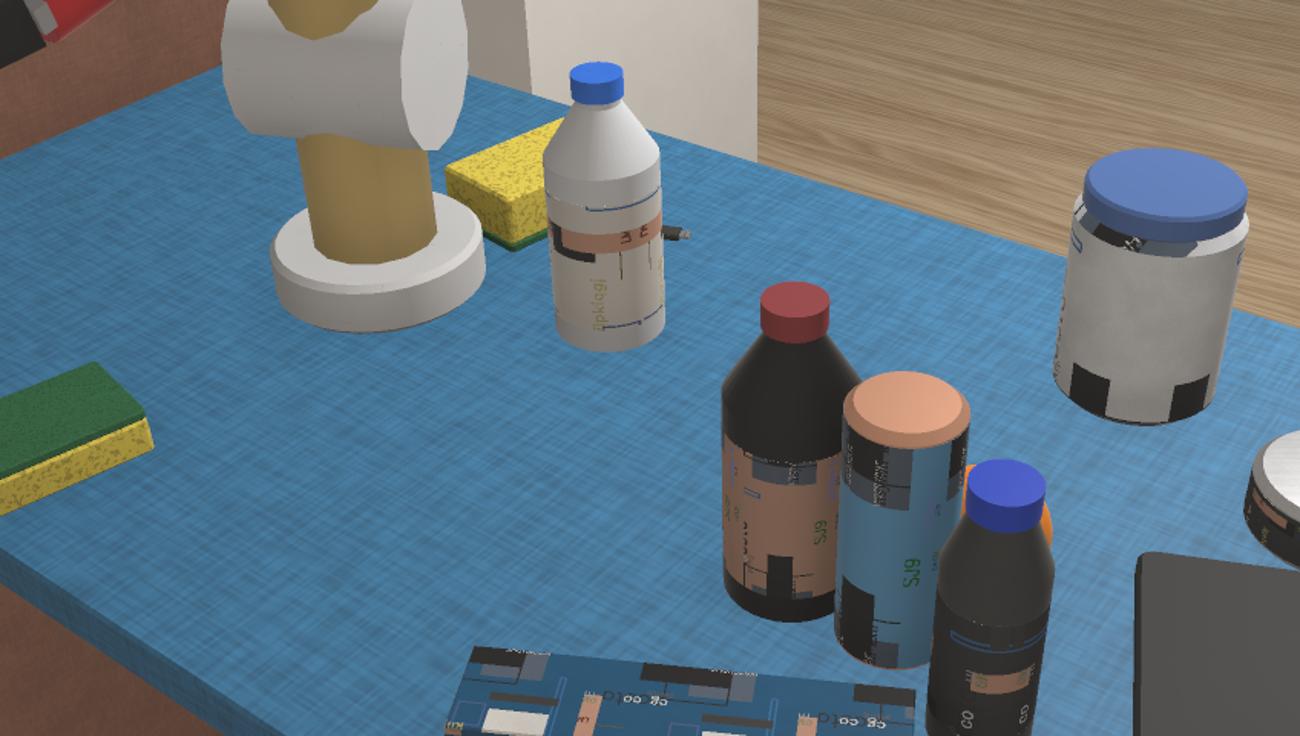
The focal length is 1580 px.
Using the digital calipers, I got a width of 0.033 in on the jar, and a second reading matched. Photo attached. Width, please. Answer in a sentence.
It looks closer to 3.4 in, so I'd double-check that 0.033 in.
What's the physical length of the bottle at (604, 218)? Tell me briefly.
Probably 6.7 in.
